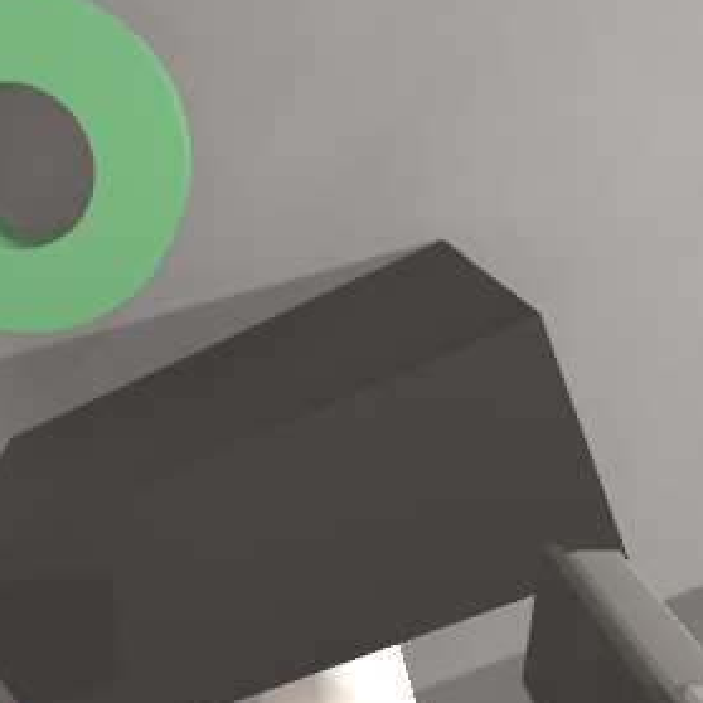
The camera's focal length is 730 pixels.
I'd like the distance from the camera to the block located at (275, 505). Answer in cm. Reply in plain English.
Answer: Roughly 12.4cm from the viewpoint.
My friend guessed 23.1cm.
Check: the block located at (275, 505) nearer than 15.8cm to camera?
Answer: yes
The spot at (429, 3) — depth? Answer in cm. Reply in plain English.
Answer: About 15.3cm.
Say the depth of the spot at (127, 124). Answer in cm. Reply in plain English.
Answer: I'd say 13.3cm.
